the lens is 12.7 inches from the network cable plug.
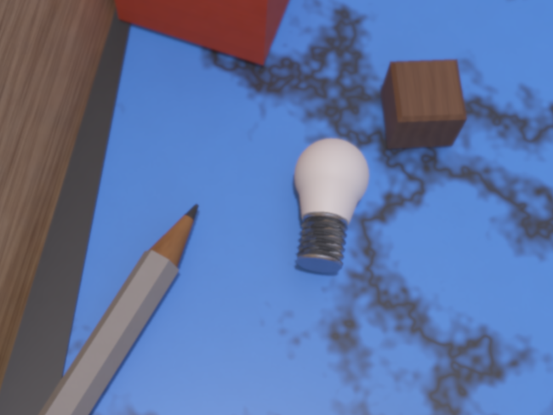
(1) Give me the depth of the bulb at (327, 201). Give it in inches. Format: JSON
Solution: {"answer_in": 8.4}
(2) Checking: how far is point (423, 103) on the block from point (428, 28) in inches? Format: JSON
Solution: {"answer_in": 1.6}
